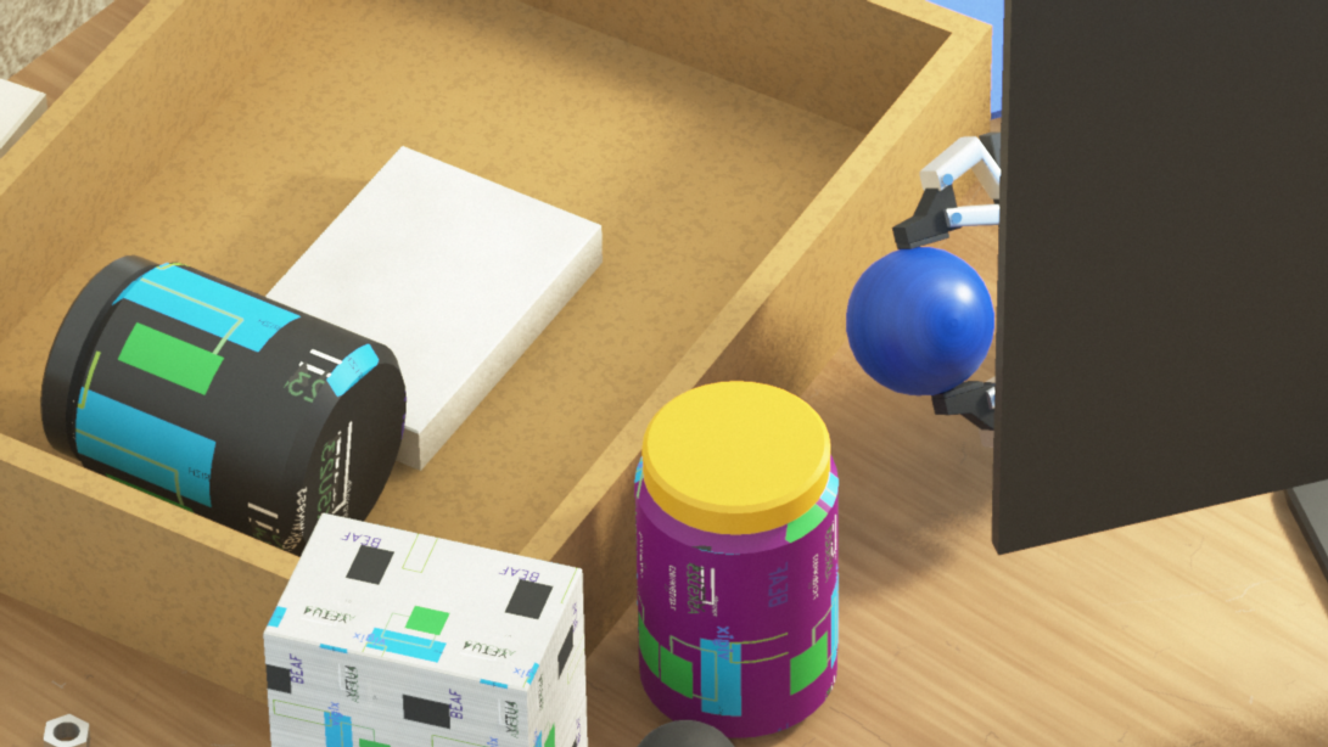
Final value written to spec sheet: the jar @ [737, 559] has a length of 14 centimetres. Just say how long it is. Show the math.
Physical span ~ 14.0 cm (as stated)
There's nothing to calculate: the length is 14.0 cm.
